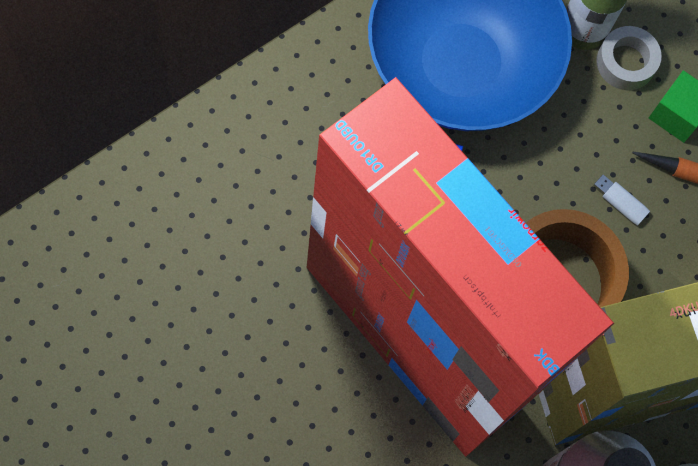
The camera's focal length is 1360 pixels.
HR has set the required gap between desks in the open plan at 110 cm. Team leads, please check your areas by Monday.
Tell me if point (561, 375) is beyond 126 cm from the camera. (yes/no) no
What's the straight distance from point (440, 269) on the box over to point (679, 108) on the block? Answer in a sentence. I get 42 cm.
